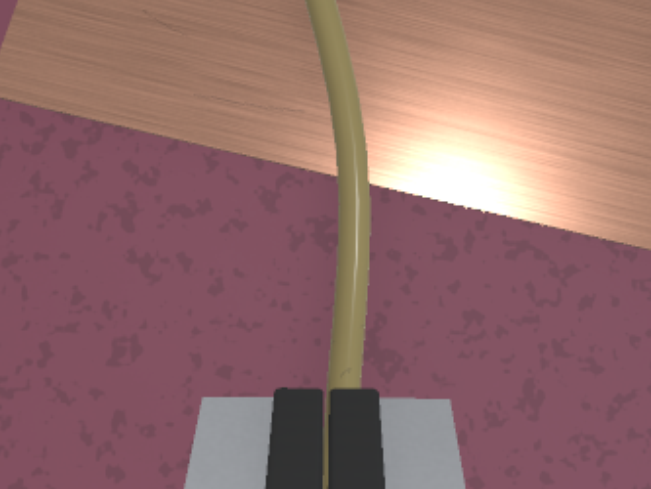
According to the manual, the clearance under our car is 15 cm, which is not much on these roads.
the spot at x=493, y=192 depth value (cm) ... 15
